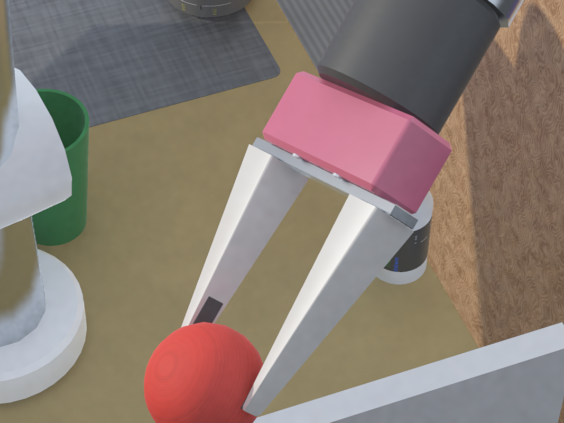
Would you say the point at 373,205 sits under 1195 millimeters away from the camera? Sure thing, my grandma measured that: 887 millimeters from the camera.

Yep.

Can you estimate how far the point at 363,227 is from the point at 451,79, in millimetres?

Approximately 105 millimeters.

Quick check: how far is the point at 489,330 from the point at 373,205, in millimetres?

Approximately 1401 millimeters.

